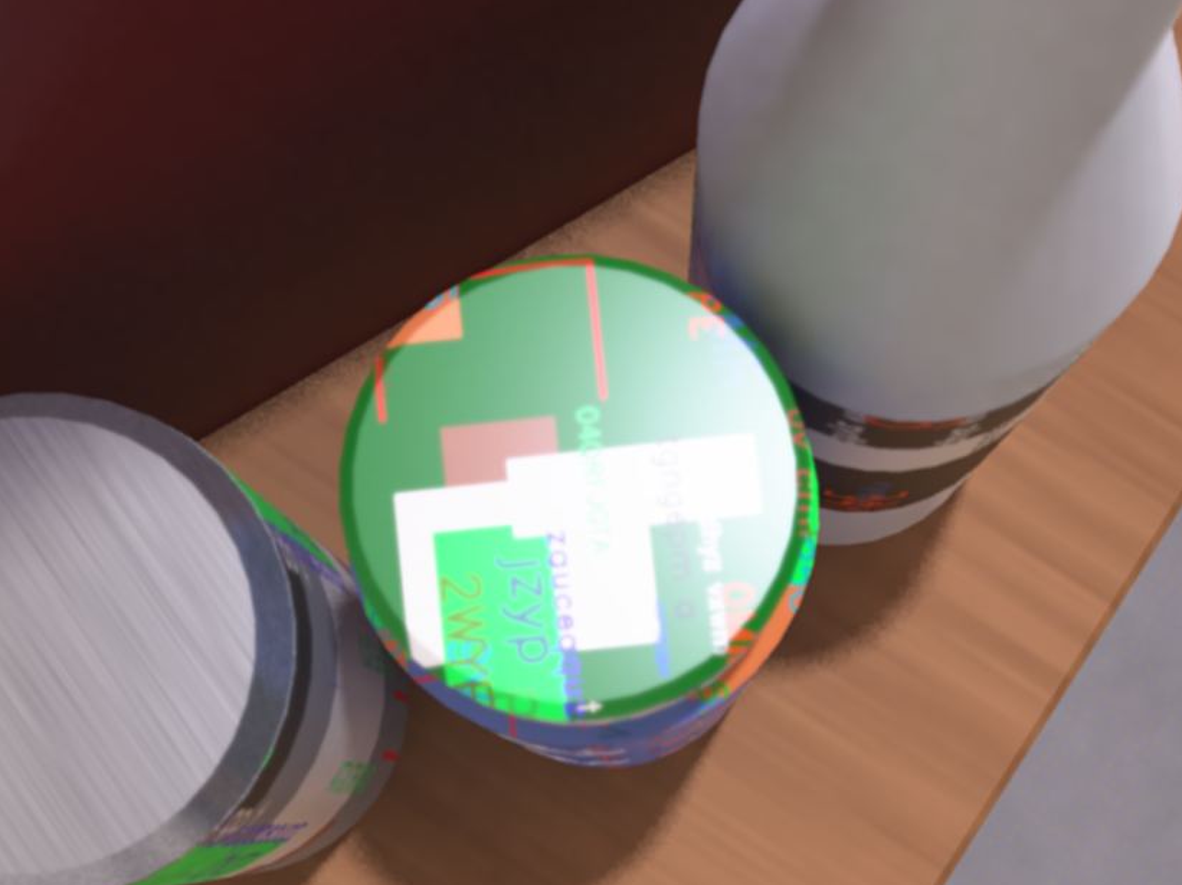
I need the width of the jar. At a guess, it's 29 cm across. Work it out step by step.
Depth: about 22.6 cm
Endpoints: (365, 383), (791, 618)
Size in pixels = sqrt((791 - 365)^2 + (618 - 383)^2) = 487 px
Focal length: about 1870 px
True size = depth * size in pixels / focal length = 22.6 * 487 / 1870 = 5.9 cm
